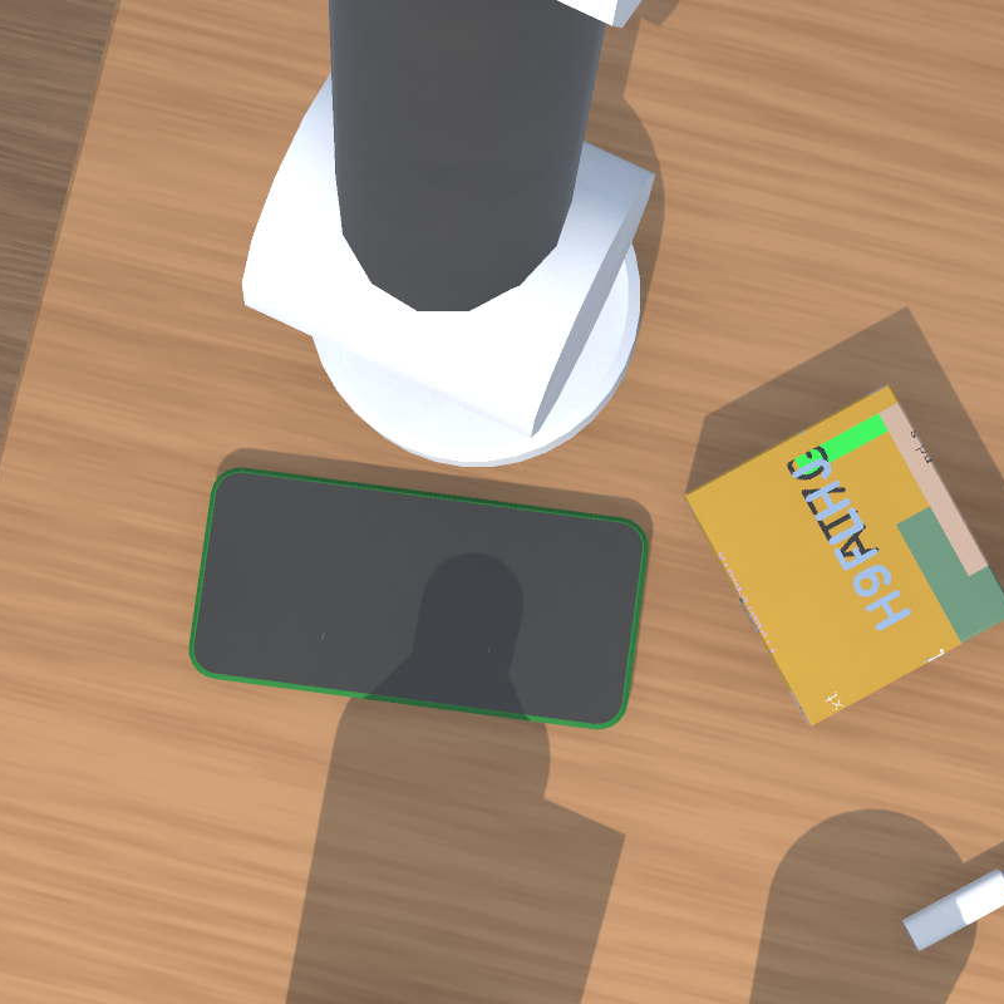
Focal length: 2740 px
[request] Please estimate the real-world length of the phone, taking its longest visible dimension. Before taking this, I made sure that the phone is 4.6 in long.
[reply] It's 4.6 in.
